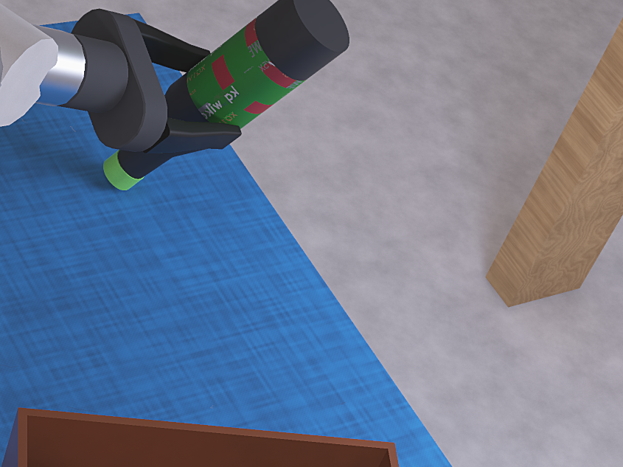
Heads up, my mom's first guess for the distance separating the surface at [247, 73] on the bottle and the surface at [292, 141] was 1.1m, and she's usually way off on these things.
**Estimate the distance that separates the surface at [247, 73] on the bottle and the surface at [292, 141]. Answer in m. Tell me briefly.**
Looks like 1.33m.

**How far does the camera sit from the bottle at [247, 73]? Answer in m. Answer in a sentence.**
It's about 1.29m away.

